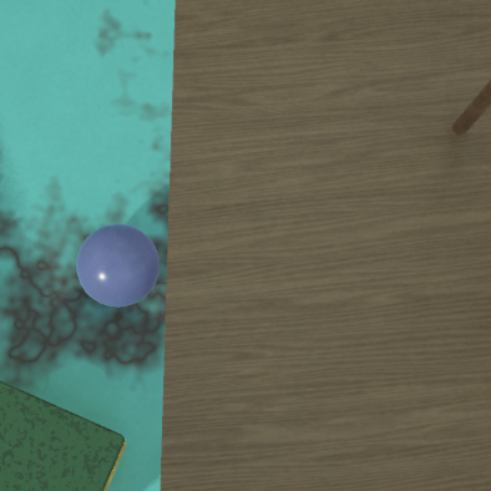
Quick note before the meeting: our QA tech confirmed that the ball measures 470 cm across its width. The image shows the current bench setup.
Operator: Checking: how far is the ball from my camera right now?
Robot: 35.2 cm.
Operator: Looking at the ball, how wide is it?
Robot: That 470 cm doesn't fit this picture. I'd estimate 4.1 cm.
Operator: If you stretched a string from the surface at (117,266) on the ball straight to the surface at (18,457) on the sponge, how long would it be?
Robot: 10.2 cm.
